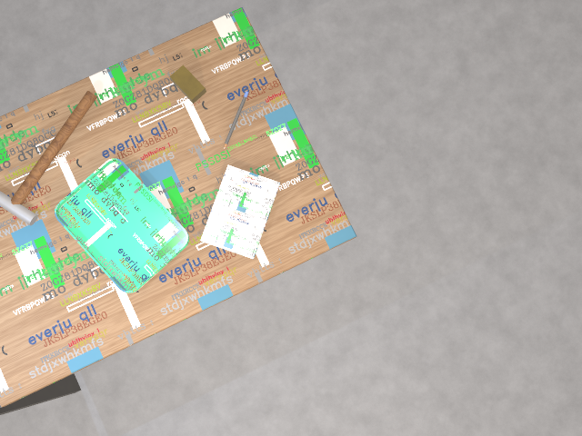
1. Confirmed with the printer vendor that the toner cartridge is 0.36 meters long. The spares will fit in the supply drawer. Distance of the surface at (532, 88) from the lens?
The camera is separated from the surface at (532, 88) by 2.42 meters.
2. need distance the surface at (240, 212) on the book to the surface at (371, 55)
The direct distance between the surface at (240, 212) on the book and the surface at (371, 55) works out to 0.98 meters.
